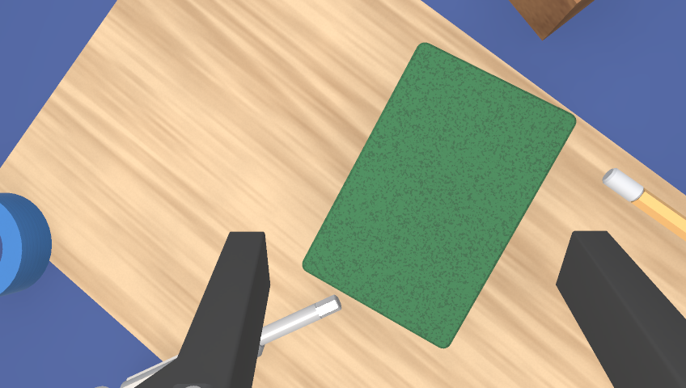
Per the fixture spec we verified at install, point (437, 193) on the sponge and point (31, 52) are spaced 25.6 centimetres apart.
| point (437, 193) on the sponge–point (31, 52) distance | 25.6 centimetres |
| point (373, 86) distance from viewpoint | 25.7 centimetres |
